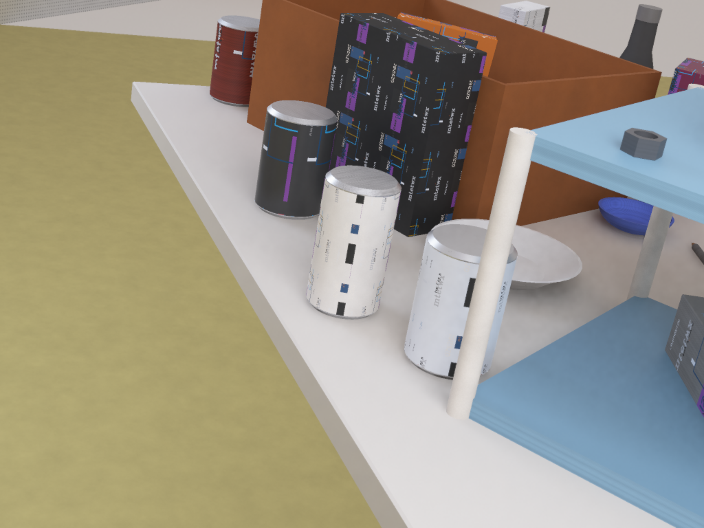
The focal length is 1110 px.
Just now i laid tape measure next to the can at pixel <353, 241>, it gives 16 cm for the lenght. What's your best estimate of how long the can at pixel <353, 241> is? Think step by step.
True size: about 16.0 cm (your figure)
Answer: 16.0 cm
